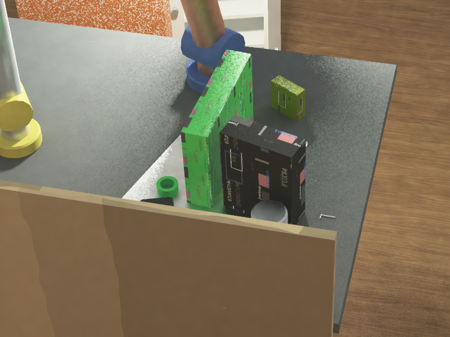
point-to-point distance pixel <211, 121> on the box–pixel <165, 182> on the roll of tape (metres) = 0.23
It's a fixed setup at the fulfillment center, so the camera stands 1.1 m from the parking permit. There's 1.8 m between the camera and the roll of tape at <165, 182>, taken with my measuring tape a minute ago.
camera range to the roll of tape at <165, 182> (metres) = 1.8
